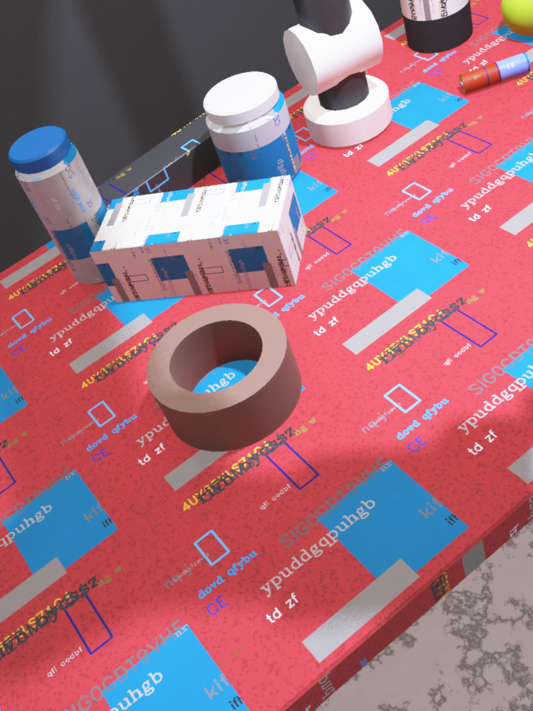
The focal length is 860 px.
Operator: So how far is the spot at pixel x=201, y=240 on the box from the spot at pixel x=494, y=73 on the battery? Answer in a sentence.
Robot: The 3D distance between the spot at pixel x=201, y=240 on the box and the spot at pixel x=494, y=73 on the battery comes to 37.7 centimetres.
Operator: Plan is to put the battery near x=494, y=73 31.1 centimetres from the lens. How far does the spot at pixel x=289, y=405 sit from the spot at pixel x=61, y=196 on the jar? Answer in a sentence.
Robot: The Euclidean distance from the spot at pixel x=61, y=196 on the jar to the spot at pixel x=289, y=405 measures 29.3 centimetres.
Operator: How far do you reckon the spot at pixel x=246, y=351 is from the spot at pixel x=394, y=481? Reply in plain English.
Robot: Straight-line distance, the spot at pixel x=246, y=351 to the spot at pixel x=394, y=481: 18 centimetres.
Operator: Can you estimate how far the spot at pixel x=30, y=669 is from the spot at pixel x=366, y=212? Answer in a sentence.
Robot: The 3D distance between the spot at pixel x=366, y=212 and the spot at pixel x=30, y=669 comes to 49.1 centimetres.
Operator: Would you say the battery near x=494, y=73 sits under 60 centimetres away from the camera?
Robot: no
